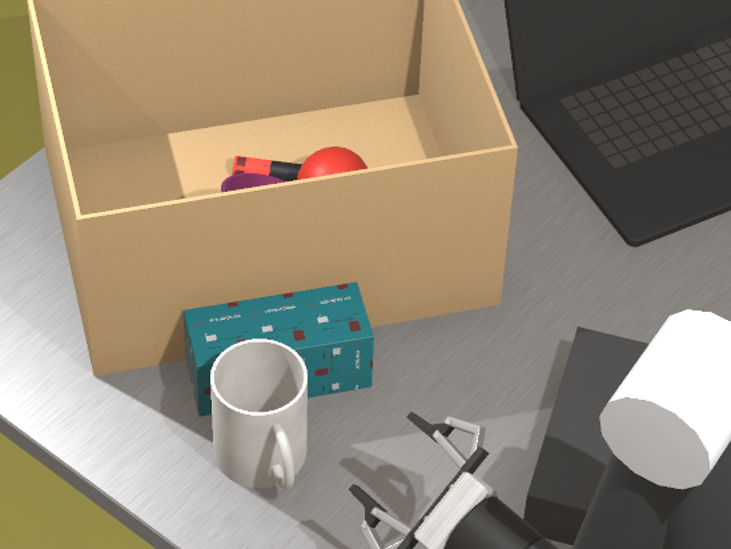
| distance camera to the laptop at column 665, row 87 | 236 cm |
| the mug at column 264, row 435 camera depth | 196 cm |
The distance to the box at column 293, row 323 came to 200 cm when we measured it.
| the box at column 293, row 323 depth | 200 cm |
